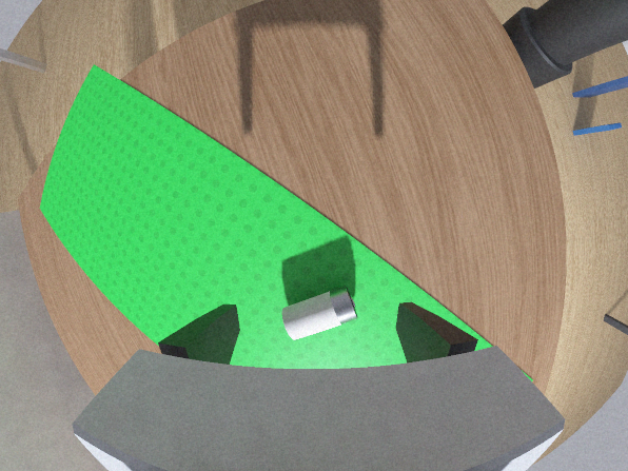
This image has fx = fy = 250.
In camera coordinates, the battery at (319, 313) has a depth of 6.4 in.
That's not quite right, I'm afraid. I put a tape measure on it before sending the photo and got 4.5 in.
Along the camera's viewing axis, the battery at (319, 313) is 4.5 in out.
